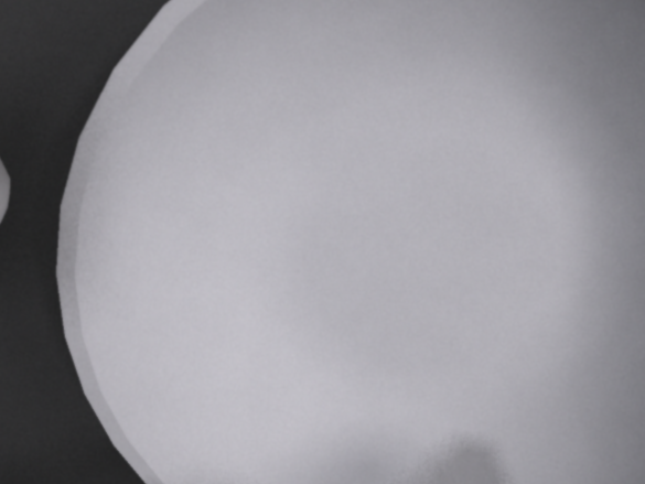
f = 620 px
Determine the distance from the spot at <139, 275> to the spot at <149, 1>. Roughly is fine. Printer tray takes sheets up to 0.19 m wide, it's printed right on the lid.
0.05 m.
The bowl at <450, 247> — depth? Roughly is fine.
0.14 m.
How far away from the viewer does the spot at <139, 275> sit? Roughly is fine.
0.12 m.
